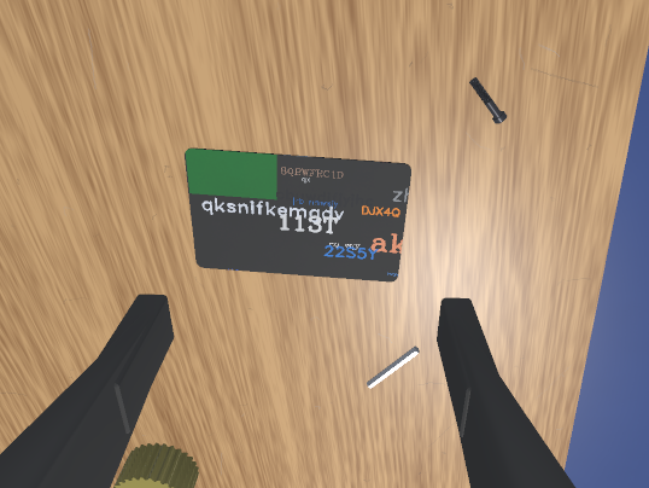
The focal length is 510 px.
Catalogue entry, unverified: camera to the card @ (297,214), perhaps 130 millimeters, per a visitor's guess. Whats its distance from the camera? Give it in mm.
Around 204 millimeters.
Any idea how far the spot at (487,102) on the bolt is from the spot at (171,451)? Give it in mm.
Around 240 millimeters.
